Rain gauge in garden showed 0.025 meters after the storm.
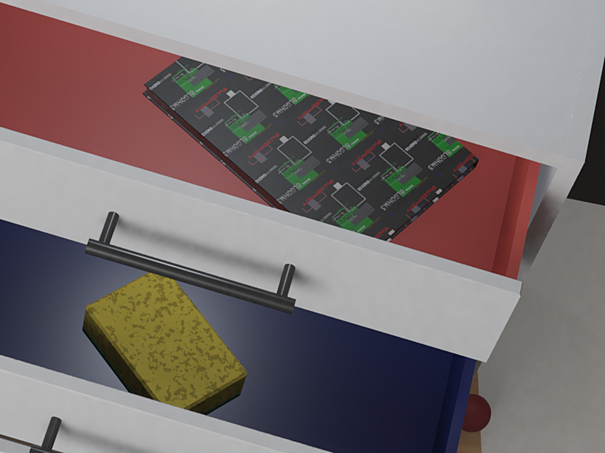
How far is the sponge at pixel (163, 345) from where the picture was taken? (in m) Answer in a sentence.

The sponge at pixel (163, 345) is at a depth of 1.49 meters.

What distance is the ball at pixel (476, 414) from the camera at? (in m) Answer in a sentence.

The ball at pixel (476, 414) has a depth from the camera of 1.92 meters.

